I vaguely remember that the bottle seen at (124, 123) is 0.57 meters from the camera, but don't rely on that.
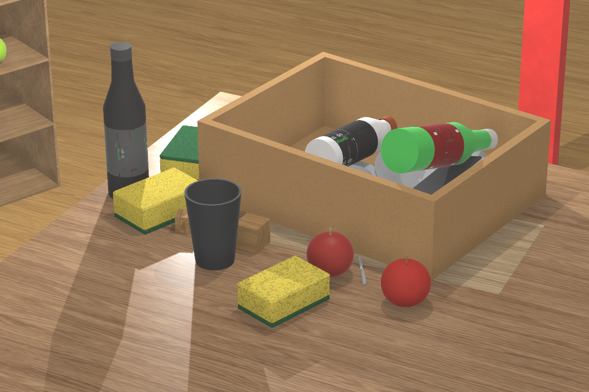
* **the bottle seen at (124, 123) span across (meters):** 0.06
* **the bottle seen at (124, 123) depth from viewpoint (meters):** 2.49
